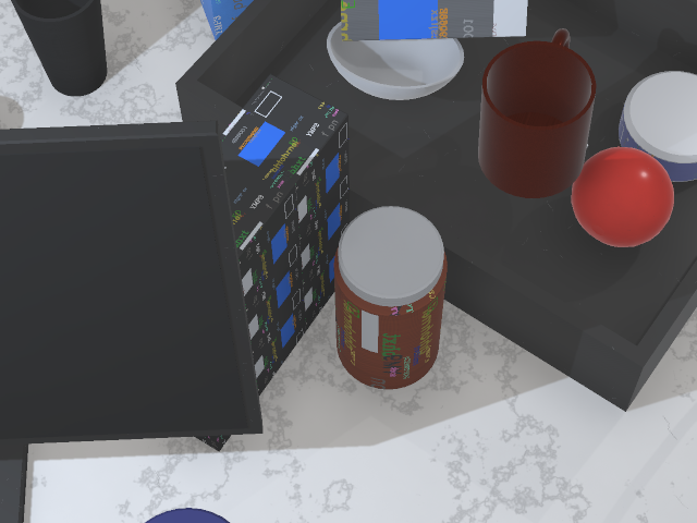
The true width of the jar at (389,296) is 7 centimeters.
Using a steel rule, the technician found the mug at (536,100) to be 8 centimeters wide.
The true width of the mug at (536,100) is 8 centimeters.
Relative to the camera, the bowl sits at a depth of 122 centimeters.
